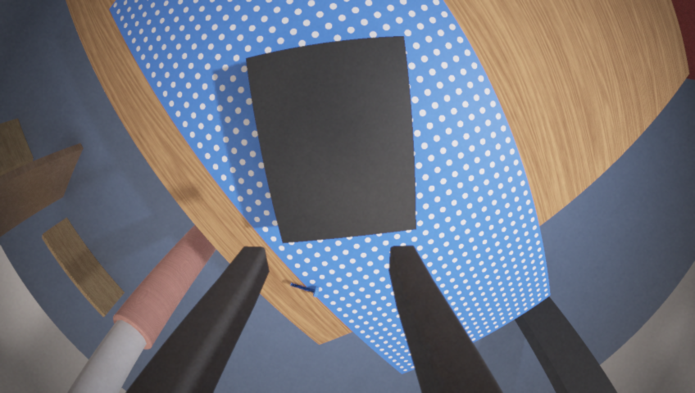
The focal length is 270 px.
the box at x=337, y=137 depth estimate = 7.2 in
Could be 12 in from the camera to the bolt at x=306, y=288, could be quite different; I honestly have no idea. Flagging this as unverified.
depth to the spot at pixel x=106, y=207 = 40.8 in
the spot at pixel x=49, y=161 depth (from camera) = 26.6 in
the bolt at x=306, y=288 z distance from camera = 11 in
